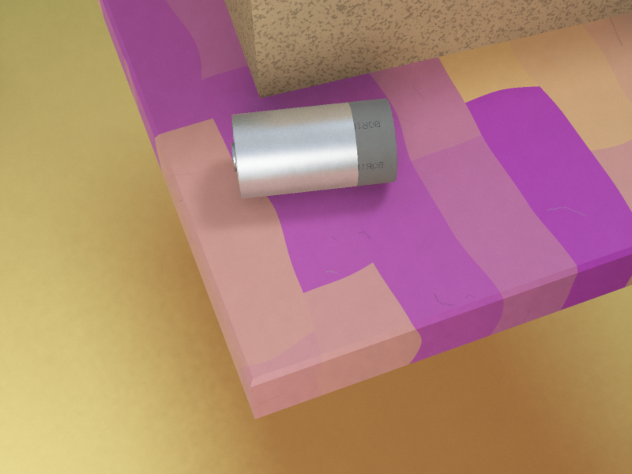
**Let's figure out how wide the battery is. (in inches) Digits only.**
1.3

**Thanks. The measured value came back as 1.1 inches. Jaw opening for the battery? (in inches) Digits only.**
1.1

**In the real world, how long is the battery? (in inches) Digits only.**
2.1

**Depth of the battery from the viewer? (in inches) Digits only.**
12.8

